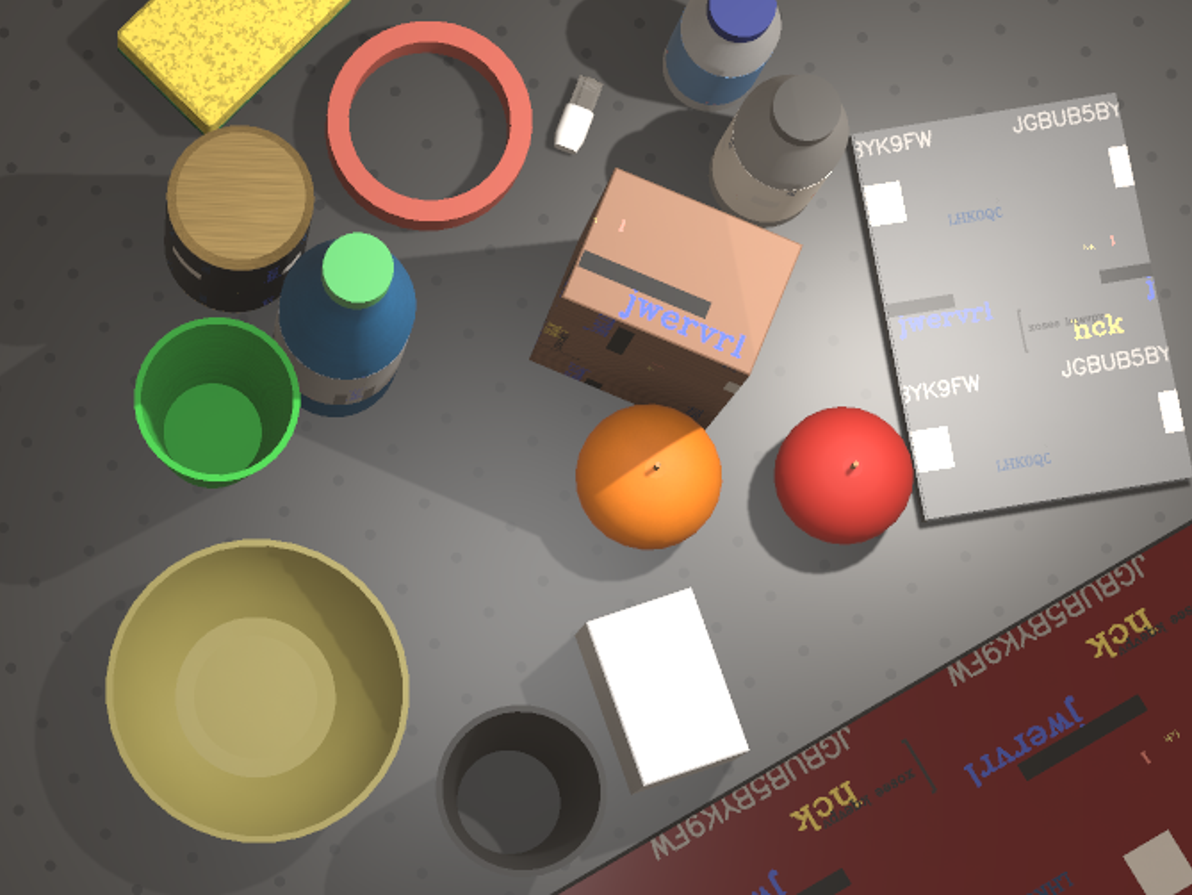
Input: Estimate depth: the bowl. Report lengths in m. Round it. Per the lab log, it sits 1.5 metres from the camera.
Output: 1.5 metres.
